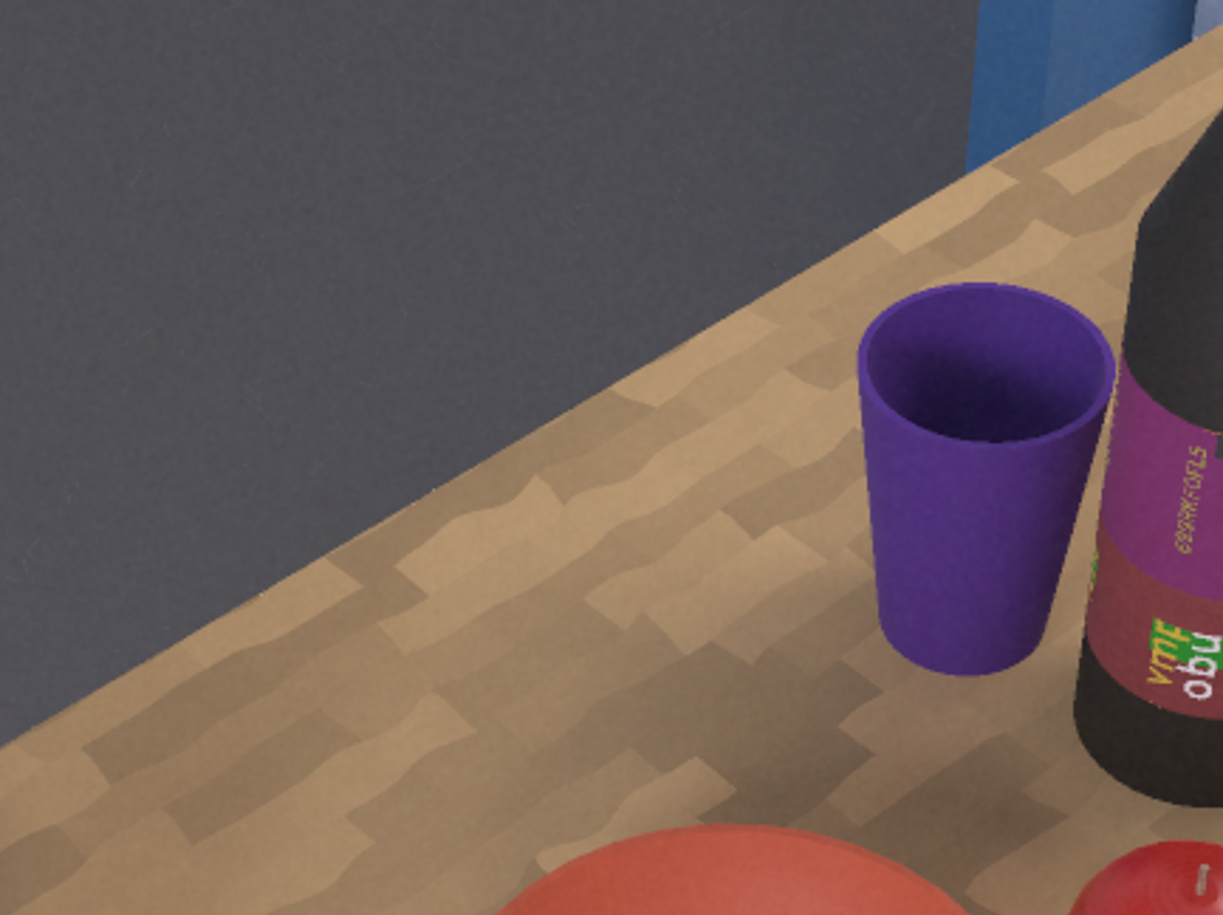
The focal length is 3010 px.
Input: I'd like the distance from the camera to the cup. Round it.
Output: roughly 0.9 meters
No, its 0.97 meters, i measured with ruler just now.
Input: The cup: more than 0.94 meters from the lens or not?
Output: yes
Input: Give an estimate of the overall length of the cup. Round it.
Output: roughly 0.13 meters
